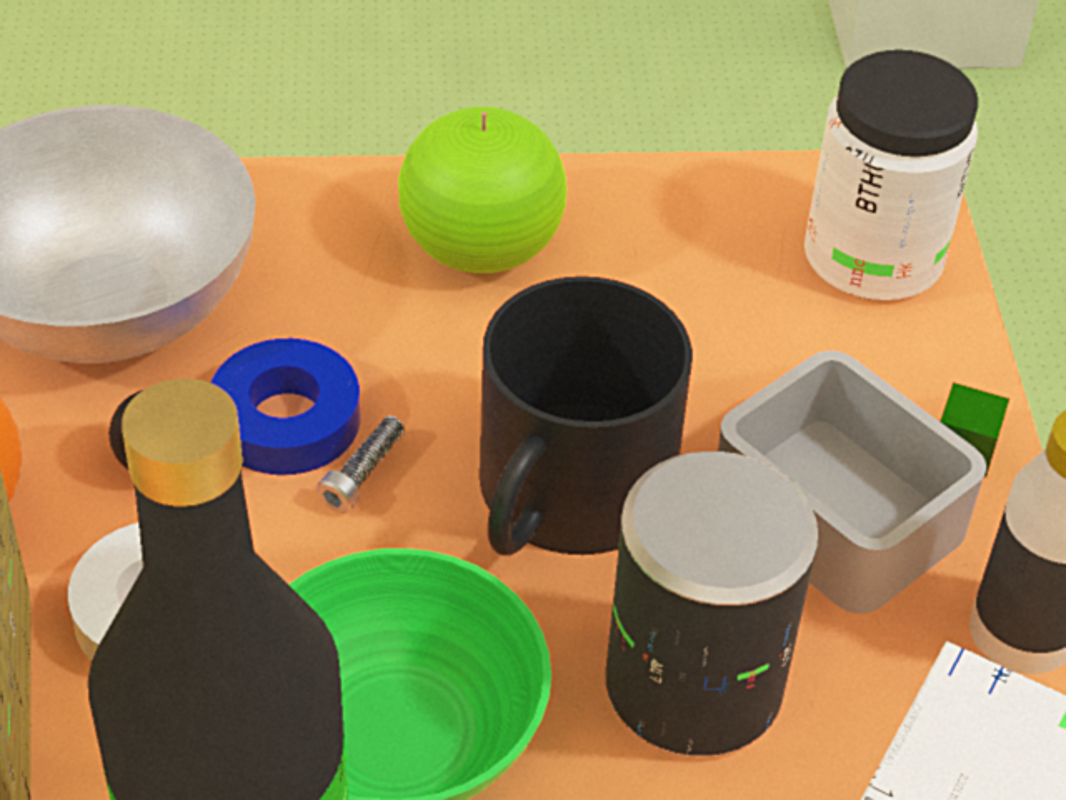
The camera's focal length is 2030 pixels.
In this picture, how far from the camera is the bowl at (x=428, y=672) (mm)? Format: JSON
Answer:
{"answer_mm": 839}
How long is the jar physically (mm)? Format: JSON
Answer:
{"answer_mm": 120}
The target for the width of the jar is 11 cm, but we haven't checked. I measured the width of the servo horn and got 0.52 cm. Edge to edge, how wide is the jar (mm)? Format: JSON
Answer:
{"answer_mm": 69}
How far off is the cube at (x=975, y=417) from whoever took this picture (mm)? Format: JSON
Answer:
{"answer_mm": 917}
